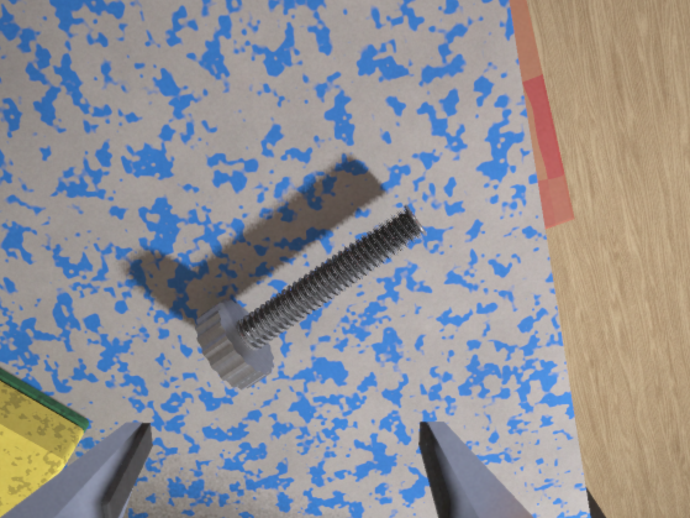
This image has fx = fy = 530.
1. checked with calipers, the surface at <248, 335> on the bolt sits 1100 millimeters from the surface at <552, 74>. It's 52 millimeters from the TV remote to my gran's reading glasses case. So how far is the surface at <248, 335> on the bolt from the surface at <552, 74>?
The Euclidean distance from the surface at <248, 335> on the bolt to the surface at <552, 74> measures 1100 millimeters.
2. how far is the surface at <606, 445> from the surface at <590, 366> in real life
The vector from the surface at <590, 366> to the surface at <606, 445> has a length of 274 millimeters.
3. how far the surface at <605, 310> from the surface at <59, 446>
As the crow flies, the surface at <605, 310> to the surface at <59, 446> is 1357 millimeters.
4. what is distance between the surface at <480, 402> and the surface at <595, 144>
The Euclidean distance from the surface at <480, 402> to the surface at <595, 144> measures 1055 millimeters.
